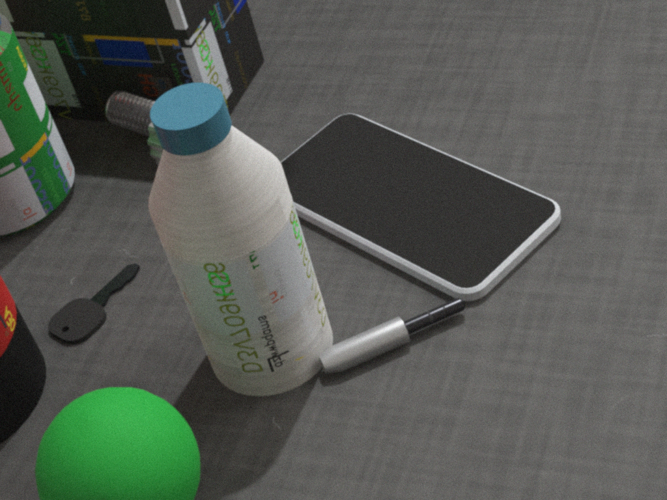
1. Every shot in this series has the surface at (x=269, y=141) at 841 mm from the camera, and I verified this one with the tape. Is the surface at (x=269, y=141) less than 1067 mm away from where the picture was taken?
Yes
